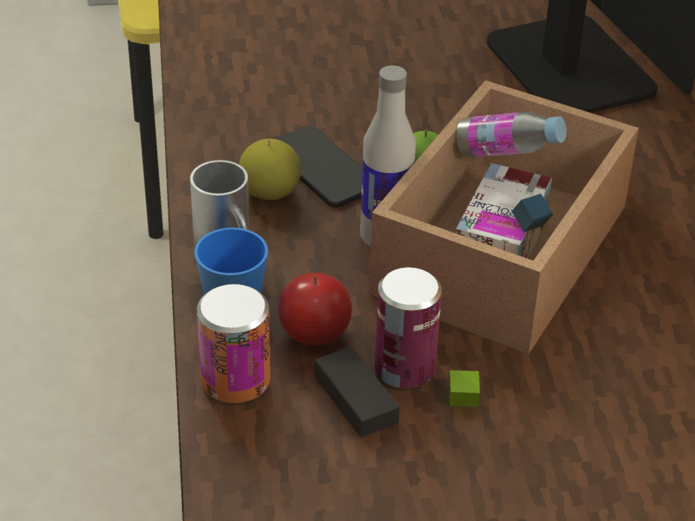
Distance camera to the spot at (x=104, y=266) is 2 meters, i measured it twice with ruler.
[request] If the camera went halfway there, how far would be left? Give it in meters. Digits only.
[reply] 1
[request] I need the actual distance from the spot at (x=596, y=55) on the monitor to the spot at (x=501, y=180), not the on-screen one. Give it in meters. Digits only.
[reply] 0.29
